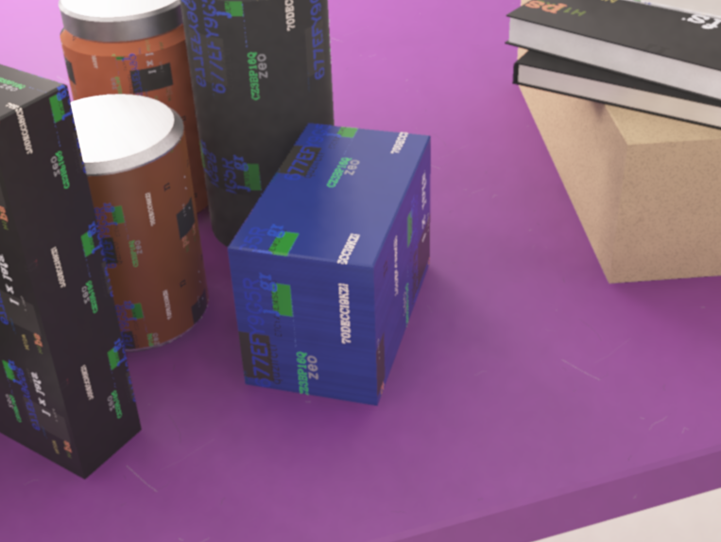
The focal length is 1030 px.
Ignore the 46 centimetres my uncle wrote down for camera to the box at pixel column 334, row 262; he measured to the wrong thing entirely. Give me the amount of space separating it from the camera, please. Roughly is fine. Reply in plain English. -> The camera sees the box at pixel column 334, row 262 at a depth of 44 centimetres.
